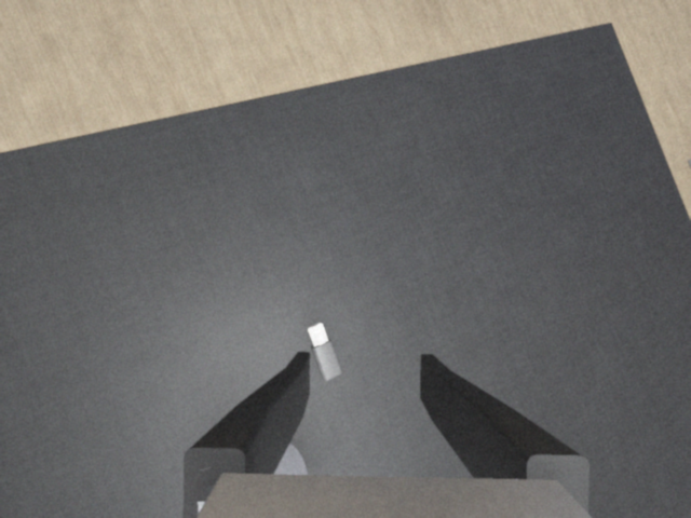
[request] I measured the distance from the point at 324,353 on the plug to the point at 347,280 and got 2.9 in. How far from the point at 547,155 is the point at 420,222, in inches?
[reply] 8.6
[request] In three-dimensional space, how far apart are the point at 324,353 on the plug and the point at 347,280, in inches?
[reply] 2.9
